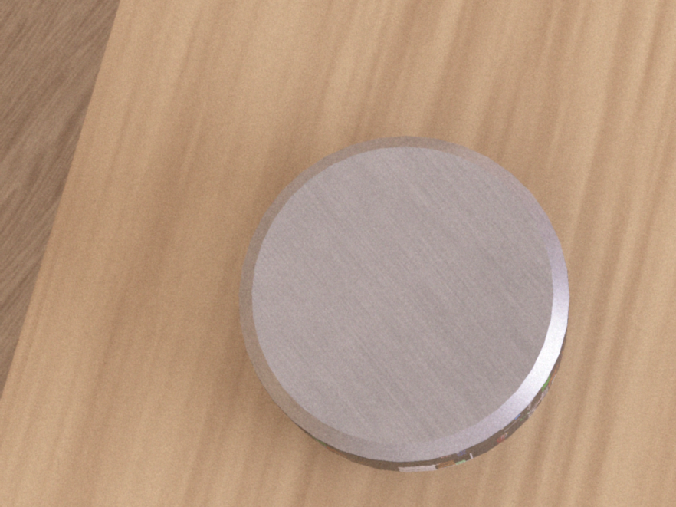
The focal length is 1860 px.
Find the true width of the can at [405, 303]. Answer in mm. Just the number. 86
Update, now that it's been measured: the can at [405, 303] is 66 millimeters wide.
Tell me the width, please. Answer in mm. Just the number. 66
